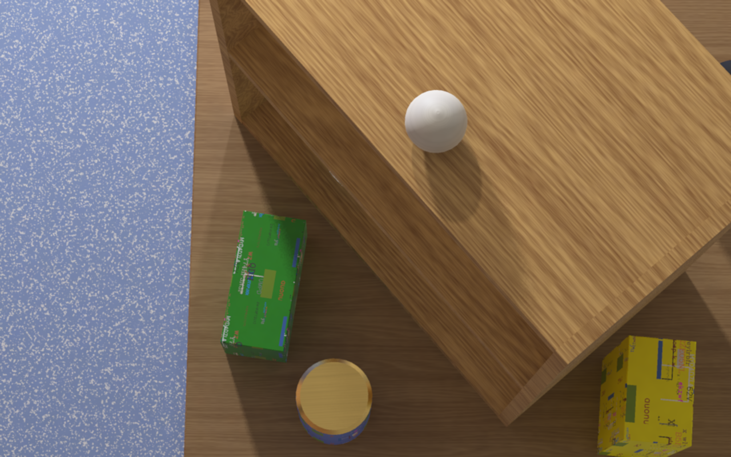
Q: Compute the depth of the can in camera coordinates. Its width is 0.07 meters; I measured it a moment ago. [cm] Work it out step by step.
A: Real span = 7.0 cm (your figure)
Opposite edges: (296, 401), (372, 401)
Span in pixels = 372 − 296 = 76 px
Focal length ≈ 1600 px
Distance = focal length × real span / span in pixels = 1600 × 7.0 / 76 = 147.4 cm
